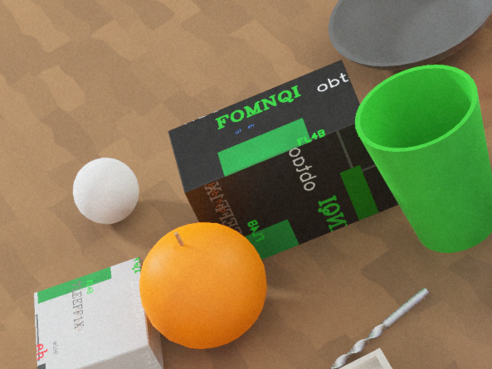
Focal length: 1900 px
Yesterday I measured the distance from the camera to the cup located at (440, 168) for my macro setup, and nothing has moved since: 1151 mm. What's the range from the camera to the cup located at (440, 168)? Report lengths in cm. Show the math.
Depth = 115.1 cm (as stated)
So the depth is 115.1 cm.
